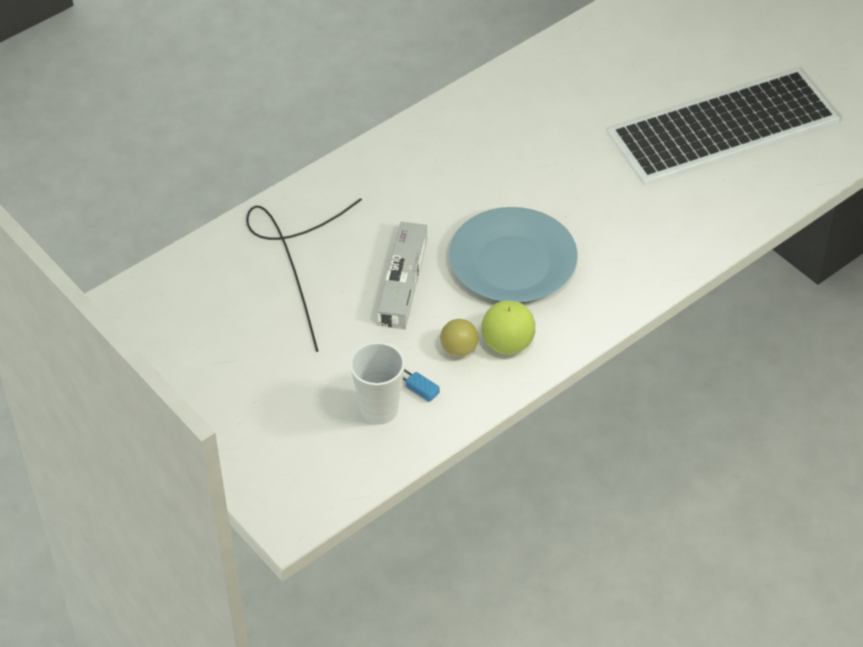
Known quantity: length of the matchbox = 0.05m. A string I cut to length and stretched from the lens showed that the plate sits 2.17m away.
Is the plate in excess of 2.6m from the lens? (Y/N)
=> N.
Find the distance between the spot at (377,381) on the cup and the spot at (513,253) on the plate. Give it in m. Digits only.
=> 0.25
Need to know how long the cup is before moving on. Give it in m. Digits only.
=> 0.09
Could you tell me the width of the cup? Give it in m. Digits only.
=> 0.05
